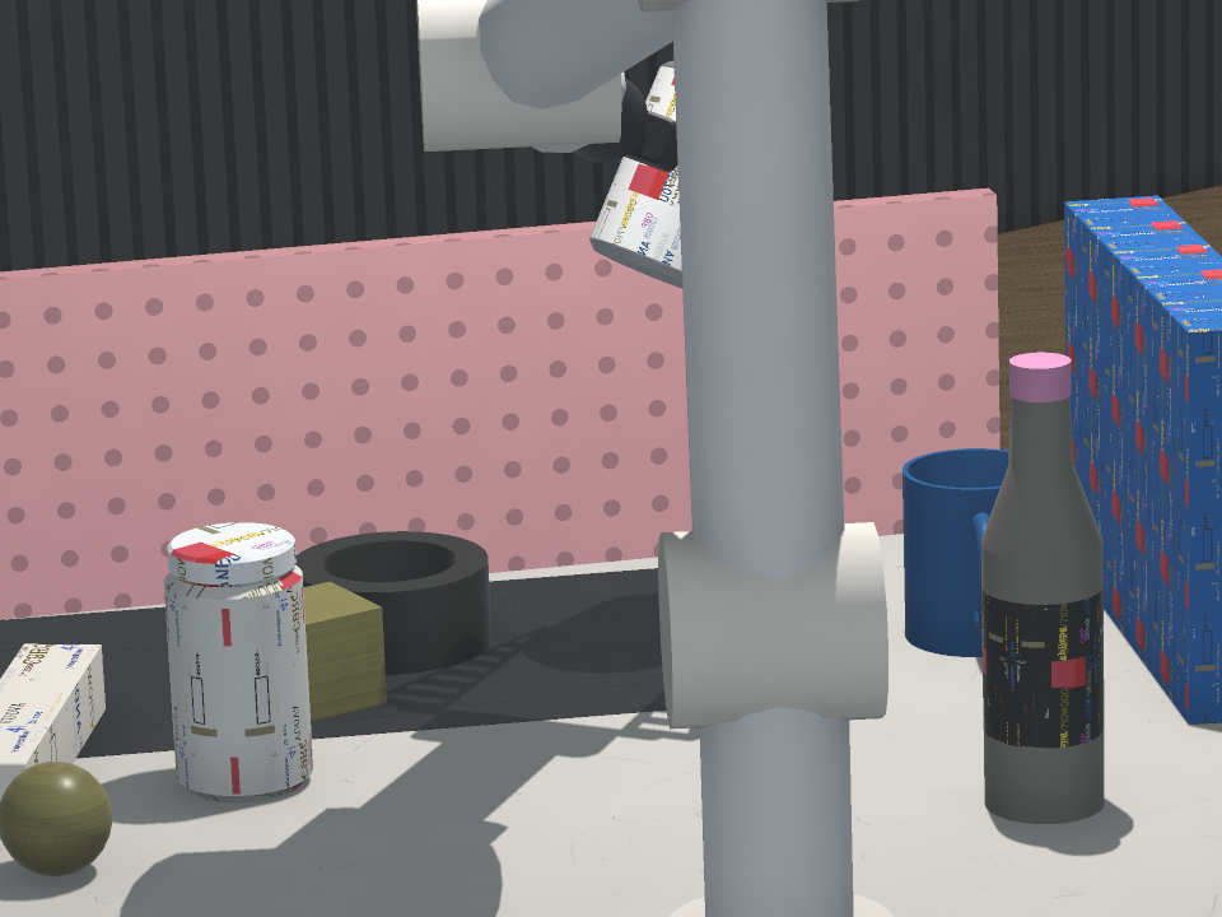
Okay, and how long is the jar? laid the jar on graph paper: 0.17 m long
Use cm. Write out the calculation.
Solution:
Physical size = 17.0 cm, as given
Answer: 17.0 cm
